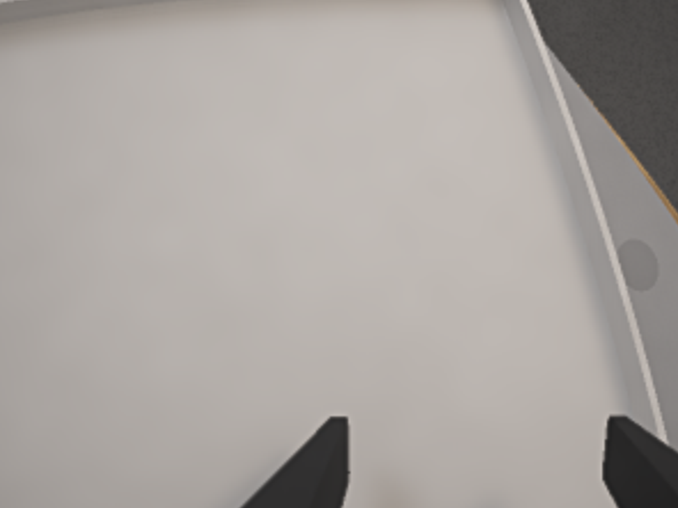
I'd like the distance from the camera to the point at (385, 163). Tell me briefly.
Depth: 6.2 inches.

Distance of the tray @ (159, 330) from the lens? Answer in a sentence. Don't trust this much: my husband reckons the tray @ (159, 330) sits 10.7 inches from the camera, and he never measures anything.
The camera is 5.3 inches from the tray @ (159, 330).

